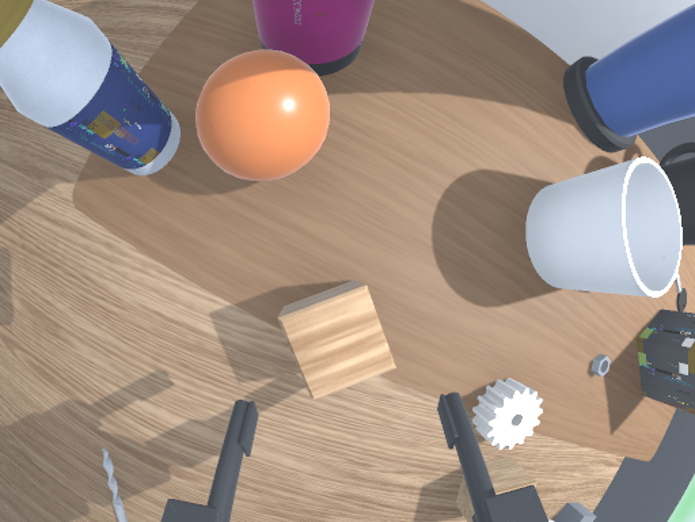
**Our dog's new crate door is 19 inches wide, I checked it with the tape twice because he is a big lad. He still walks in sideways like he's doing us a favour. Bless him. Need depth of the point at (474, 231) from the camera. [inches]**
7.6 inches

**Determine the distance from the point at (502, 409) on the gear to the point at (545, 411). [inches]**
2.7 inches

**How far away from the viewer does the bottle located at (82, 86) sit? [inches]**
3.1 inches

